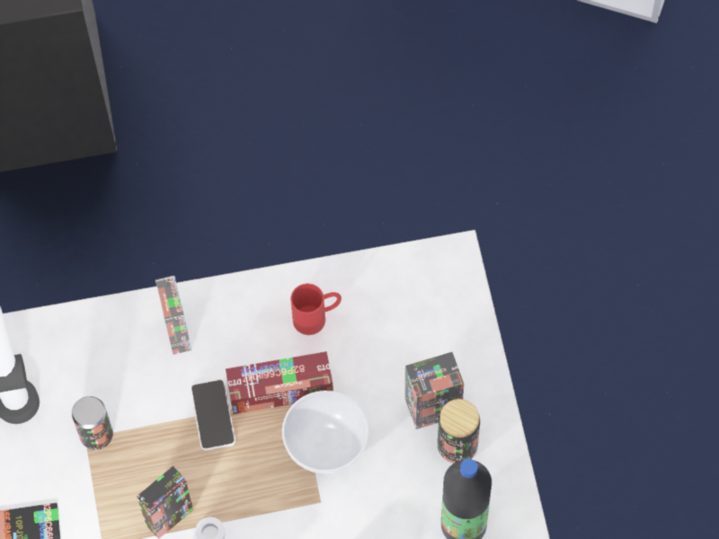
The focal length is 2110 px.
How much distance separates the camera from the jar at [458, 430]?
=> 3.94 m
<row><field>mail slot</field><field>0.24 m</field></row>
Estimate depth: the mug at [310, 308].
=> 4.21 m
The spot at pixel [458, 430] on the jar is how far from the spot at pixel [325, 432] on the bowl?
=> 0.3 m
